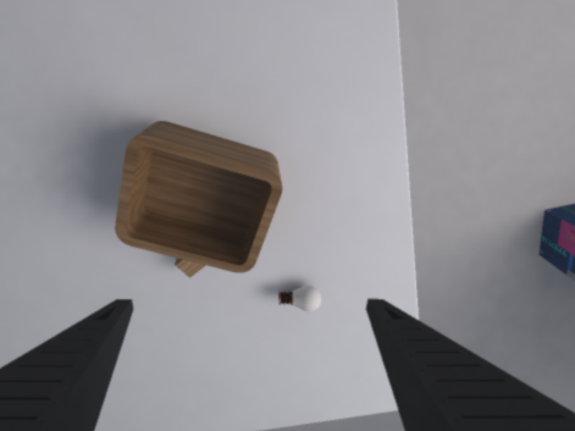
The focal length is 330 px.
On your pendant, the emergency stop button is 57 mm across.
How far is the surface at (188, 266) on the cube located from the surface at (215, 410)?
I get 251 mm.
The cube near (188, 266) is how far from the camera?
The depth is 310 mm.
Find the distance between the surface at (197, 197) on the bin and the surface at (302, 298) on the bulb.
~145 mm
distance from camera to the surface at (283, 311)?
372 mm or so.
